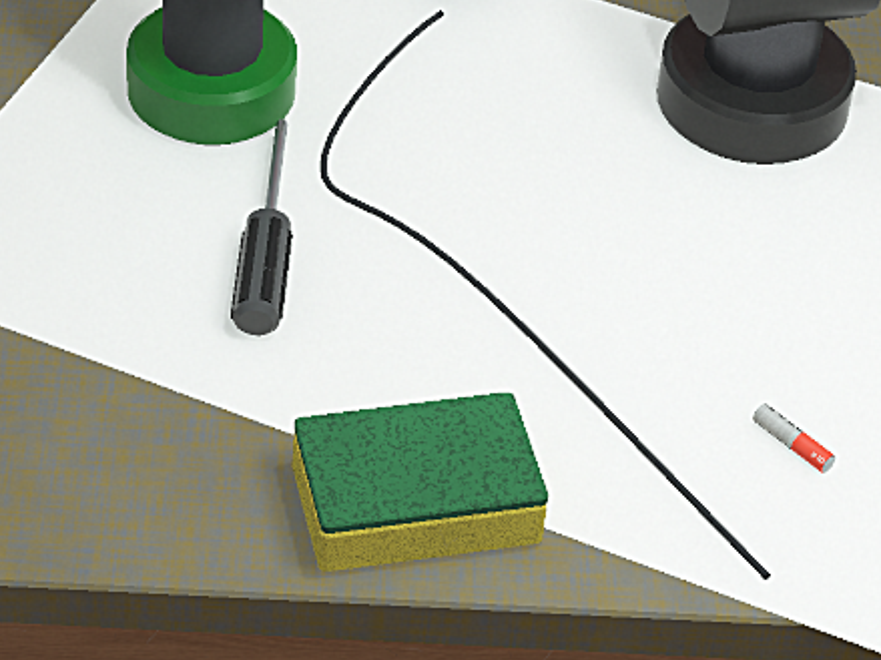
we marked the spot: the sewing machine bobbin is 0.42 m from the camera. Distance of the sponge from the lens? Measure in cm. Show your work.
Actual size ≈ 7.3 cm
Endpoints: (410, 404), (430, 555)
Size in pixels = sqrt((430 - 410)^2 + (555 - 404)^2) = 152 px
Focal length ≈ 2850 px
Distance from the camera = focal length * actual size / size in pixels = 2850 * 7.3 / 152 = 136.9 cm
